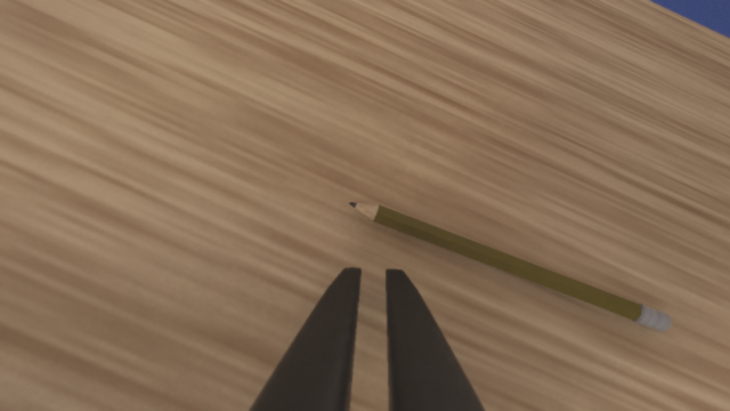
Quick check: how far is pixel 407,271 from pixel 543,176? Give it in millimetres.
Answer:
Just about 85 mm.
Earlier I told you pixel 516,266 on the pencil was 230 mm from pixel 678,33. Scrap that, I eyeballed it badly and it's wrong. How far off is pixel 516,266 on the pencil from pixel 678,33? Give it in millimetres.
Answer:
Roughly 243 mm.
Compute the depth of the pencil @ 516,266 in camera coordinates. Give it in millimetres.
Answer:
About 165 mm from the camera.
